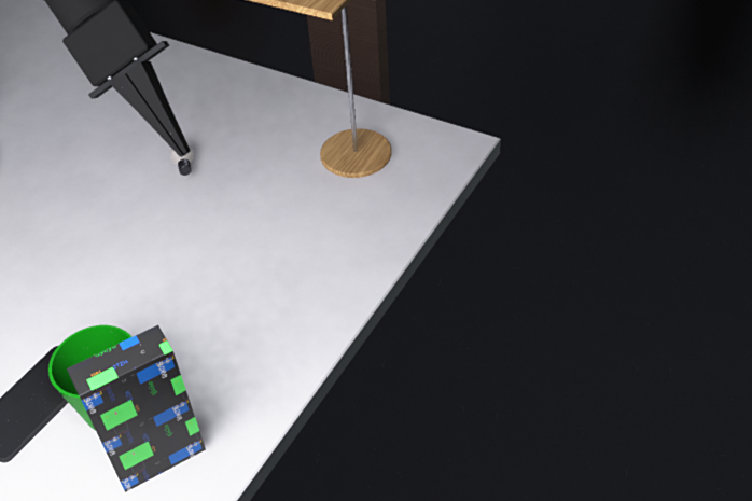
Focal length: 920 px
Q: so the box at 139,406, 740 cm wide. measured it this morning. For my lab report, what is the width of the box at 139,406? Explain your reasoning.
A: 740 cm can't be right, so I'll go by the picture.
Distance ≈ 85.0 cm
Endpoints: (96, 429), (185, 388)
Size in the image = √((185 - 96)² + (429 - 388)²) = 98 px
Physical size = distance × size in the image / focal length = 85.0 × 98 / 920 = 9.1 cm
